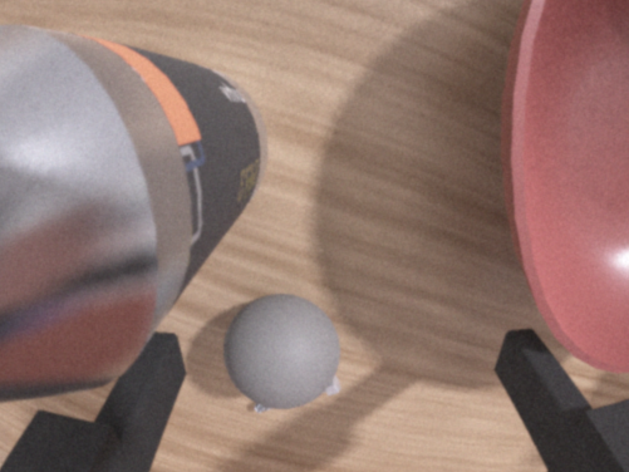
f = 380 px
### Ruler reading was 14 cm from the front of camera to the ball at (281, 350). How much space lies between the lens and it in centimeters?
14 cm

